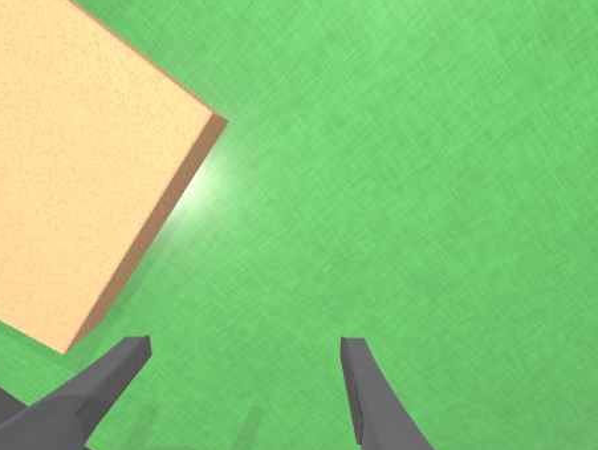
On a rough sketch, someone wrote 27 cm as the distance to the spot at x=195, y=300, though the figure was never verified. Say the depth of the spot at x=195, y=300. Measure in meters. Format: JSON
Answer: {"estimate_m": 0.192}
